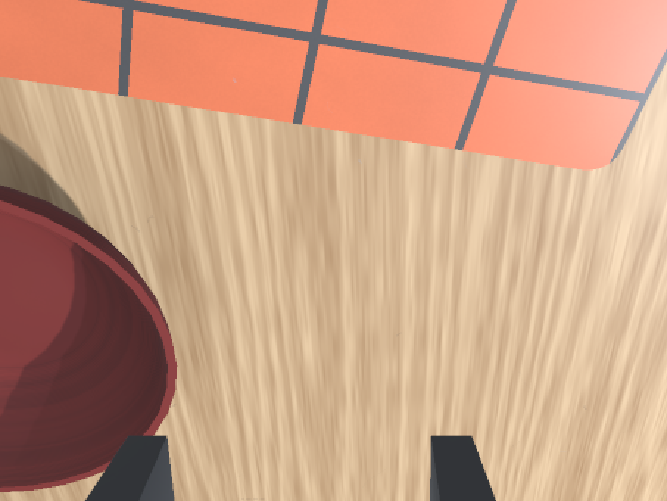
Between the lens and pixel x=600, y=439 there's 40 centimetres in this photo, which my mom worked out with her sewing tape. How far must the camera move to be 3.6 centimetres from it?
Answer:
That would be 36.4 centimetres.
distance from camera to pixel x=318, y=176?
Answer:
29.1 centimetres.
